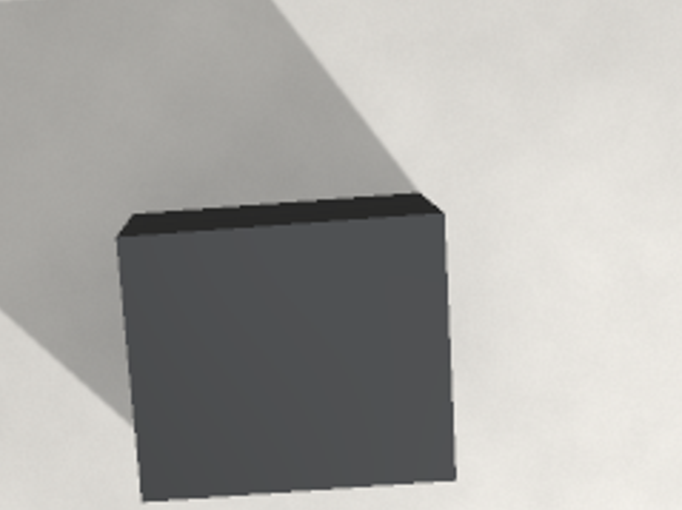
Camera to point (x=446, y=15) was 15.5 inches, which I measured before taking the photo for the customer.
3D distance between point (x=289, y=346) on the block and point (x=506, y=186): 3.8 inches
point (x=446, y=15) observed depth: 15.5 inches
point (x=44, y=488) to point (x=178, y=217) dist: 4.2 inches
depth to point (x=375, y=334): 14 inches
